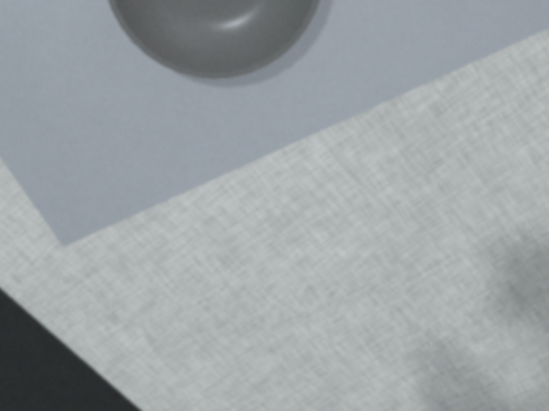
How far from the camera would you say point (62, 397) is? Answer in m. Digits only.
1.729
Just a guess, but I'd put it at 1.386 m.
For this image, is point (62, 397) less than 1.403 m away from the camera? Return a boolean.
false
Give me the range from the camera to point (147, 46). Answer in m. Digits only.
0.398
